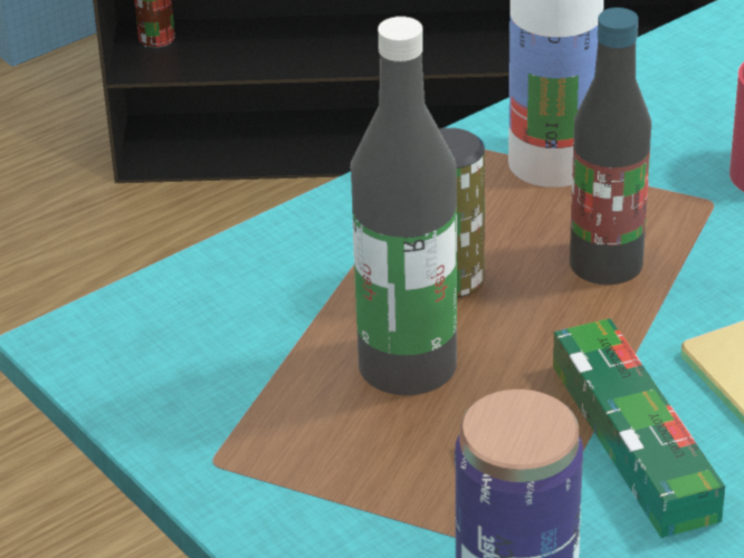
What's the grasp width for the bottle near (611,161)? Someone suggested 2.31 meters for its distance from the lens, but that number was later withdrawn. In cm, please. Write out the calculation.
Distance ≈ 167.2 cm
Edge pixels: (573, 144), (649, 148)
Size in pixels = √((649 - 573)² + (148 - 144)²) = 76 px
Focal length ≈ 2160 px
Physical size = distance × size in pixels / focal length = 167.2 × 76 / 2160 = 5.9 cm
